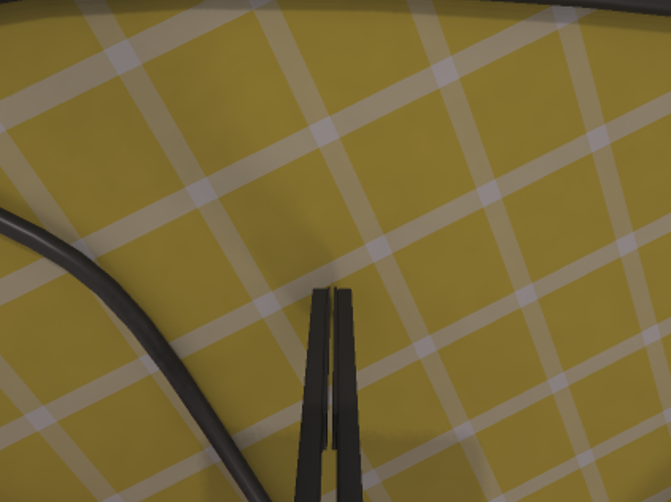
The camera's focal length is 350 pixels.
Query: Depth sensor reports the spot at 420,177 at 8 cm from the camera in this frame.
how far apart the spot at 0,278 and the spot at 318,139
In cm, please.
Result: 7 cm.
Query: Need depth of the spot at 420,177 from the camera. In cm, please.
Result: 8 cm.
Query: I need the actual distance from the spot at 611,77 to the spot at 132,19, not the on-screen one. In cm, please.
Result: 10 cm.
